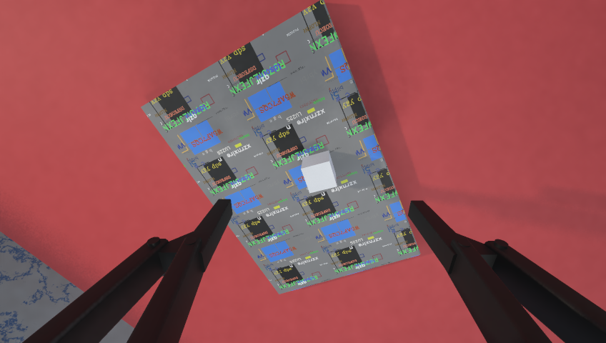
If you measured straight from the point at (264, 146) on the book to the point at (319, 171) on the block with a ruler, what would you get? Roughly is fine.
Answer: Approx. 0.05m.
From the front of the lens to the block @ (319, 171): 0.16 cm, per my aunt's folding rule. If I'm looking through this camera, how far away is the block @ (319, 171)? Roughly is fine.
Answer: I think there's been a mix-up: it looks like 0.16m, not 0.16 cm.
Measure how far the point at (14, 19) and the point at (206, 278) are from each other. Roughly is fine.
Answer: Approx. 0.25m.
